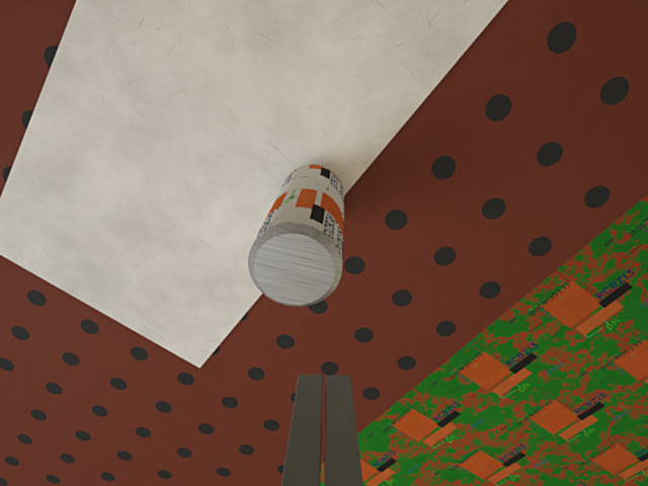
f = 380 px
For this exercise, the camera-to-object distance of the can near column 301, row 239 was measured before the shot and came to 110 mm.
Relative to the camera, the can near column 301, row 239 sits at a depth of 110 mm.
